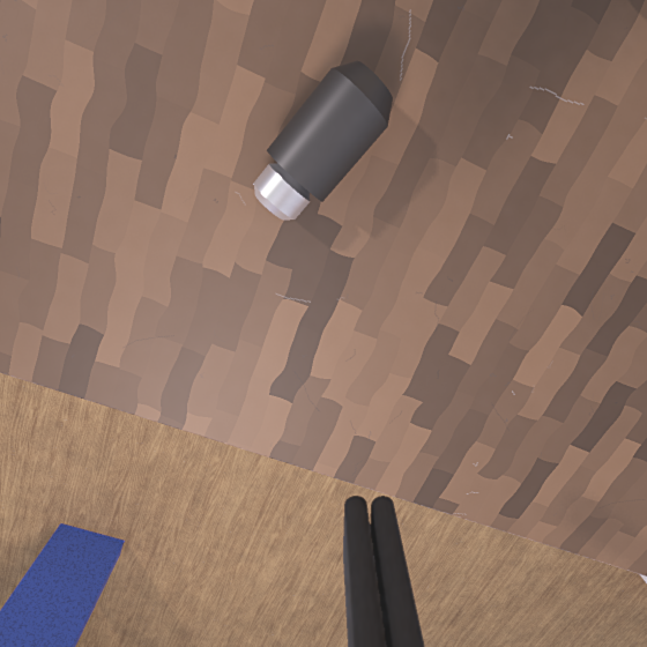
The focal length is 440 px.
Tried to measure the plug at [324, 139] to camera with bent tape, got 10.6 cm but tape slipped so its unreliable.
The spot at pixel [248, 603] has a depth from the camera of 150.9 cm.
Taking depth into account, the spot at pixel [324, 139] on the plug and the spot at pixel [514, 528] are 21.5 cm apart.
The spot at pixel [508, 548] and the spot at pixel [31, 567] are 144.2 cm apart.
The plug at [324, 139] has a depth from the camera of 13.6 cm.
